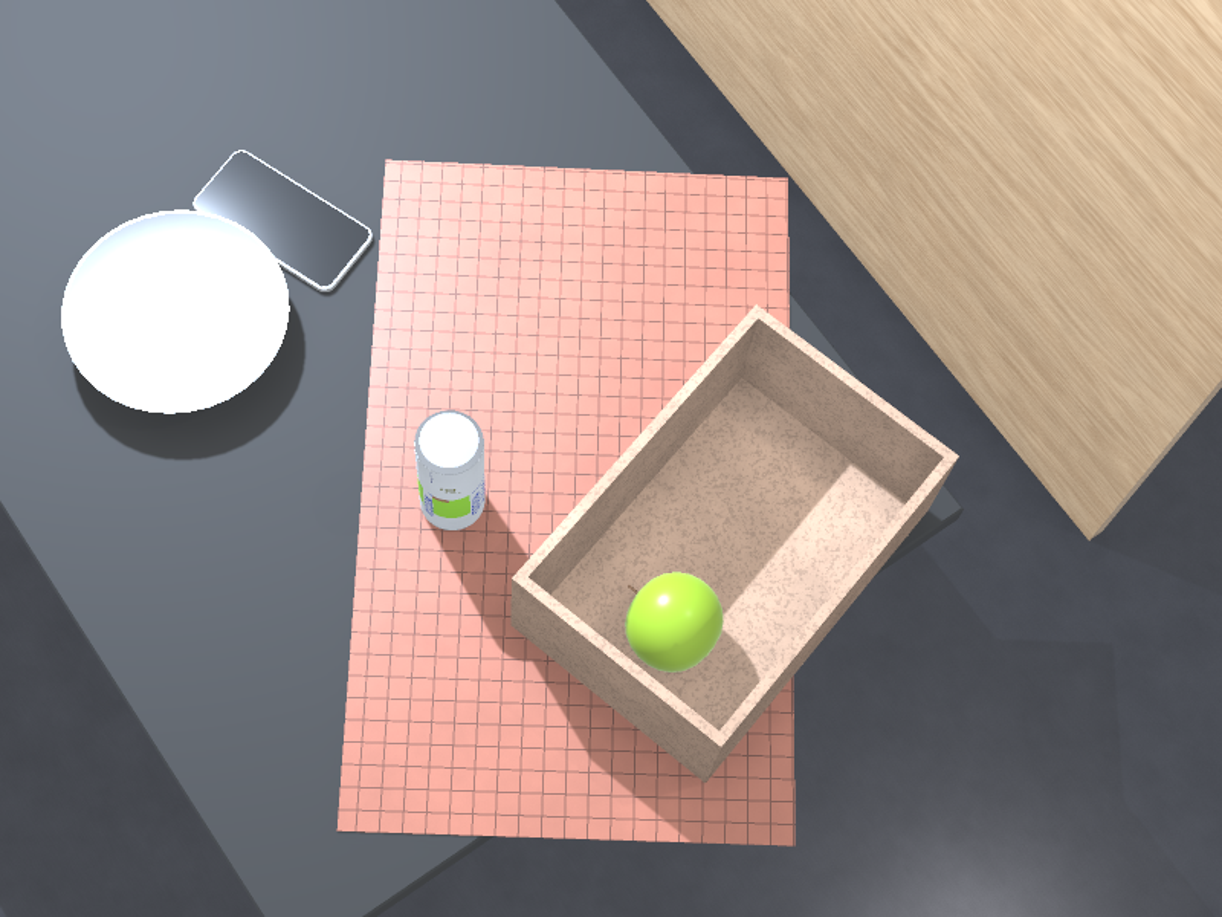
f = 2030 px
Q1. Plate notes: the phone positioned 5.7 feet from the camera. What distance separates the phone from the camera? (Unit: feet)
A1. 5.7 feet

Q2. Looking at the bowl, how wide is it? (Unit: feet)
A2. roughly 0.6 feet

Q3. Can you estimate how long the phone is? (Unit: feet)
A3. roughly 0.5 feet

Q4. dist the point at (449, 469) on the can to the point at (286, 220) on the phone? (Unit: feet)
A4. roughly 1.1 feet

